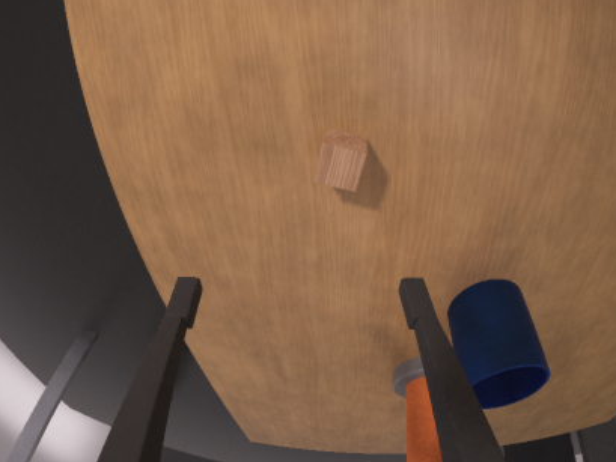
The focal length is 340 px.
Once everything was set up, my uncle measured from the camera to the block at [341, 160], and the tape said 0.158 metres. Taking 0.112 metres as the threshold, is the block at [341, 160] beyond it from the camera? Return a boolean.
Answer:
True
